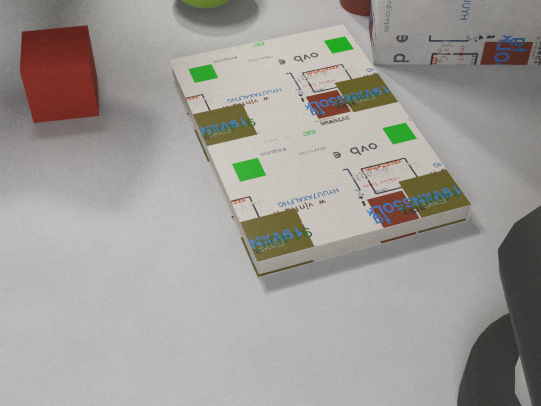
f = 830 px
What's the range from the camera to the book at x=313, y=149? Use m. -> 0.627 meters.
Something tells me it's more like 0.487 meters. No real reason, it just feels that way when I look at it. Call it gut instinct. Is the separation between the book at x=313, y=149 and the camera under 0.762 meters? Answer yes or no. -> Yes.
